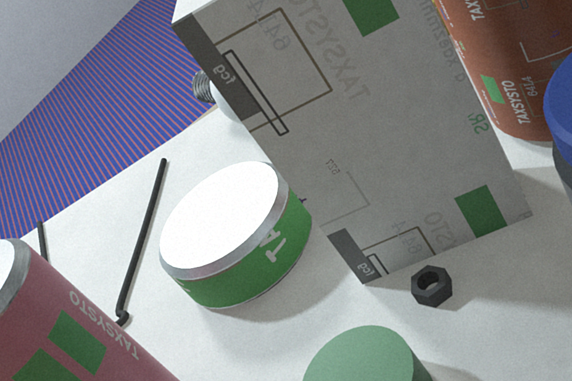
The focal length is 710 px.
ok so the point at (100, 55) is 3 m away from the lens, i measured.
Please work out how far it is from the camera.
3 m
